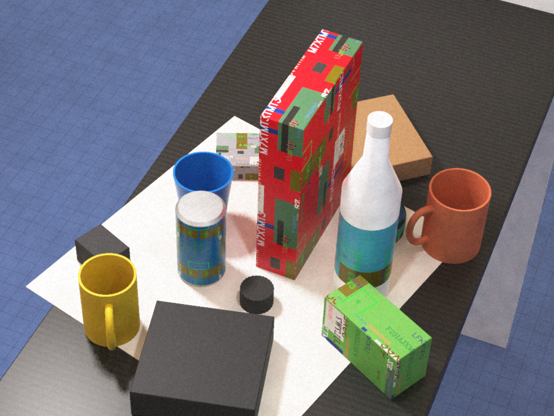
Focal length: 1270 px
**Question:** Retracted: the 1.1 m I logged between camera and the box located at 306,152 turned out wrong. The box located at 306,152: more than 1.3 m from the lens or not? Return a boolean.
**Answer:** True

